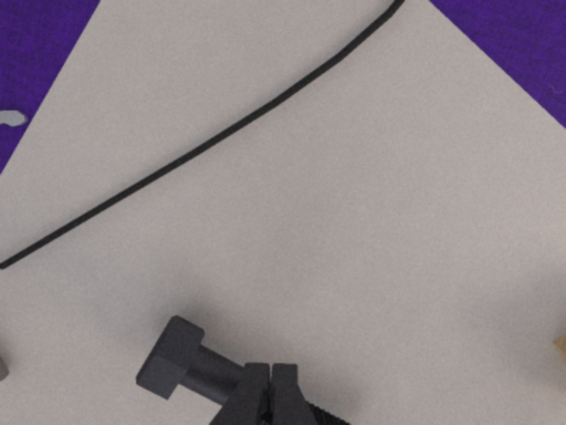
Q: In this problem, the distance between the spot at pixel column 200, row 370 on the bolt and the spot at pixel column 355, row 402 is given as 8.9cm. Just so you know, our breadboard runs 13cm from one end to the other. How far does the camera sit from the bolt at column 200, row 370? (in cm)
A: 16.1cm.
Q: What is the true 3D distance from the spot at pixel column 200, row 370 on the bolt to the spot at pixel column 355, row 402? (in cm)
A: 8.9cm.
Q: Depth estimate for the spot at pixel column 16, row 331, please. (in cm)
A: 18.3cm.
